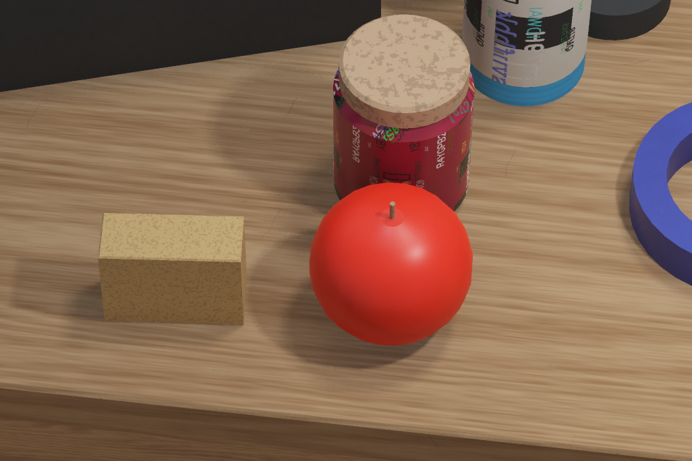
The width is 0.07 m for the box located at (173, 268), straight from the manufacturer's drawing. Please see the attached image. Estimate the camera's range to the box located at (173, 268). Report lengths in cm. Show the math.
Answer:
Physical size = 7.0 cm (your figure)
Opposite edges: (98, 266), (246, 270)
Size in the image = sqrt((246 - 98)**2 + (270 - 266)**2) = 148 px
Focal length ~ 2770 px
Distance from the camera = focal length * physical size / size in the image = 2770 * 7.0 / 148 = 131.0 cm
